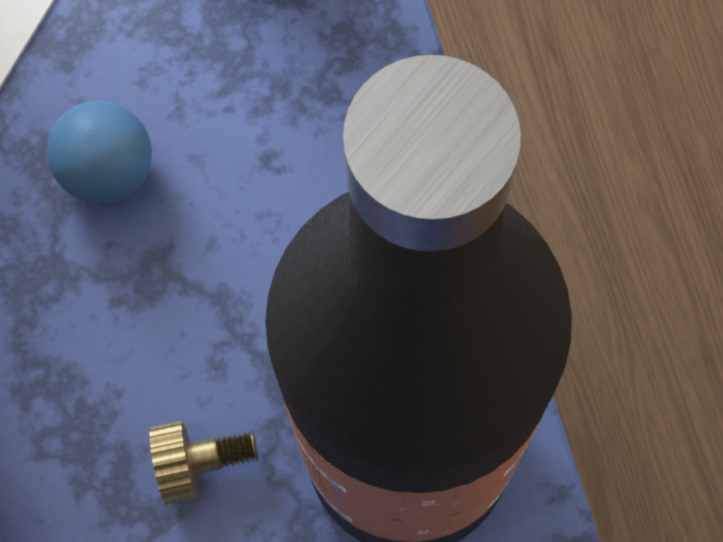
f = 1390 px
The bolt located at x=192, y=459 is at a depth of 50.2 centimetres.
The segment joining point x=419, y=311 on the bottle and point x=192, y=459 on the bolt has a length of 24 centimetres.
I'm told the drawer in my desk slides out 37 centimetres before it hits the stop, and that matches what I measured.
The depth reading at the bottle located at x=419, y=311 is 28.2 centimetres.
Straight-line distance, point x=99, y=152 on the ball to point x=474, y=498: 20.5 centimetres.
